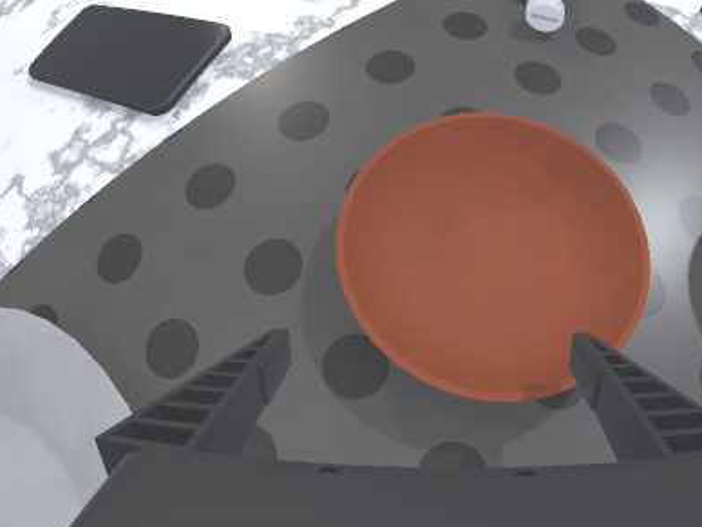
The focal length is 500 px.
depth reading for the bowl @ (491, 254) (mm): 201
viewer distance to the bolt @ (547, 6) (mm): 241
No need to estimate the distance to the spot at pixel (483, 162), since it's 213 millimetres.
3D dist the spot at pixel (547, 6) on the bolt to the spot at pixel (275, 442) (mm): 260
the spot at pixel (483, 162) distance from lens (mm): 213
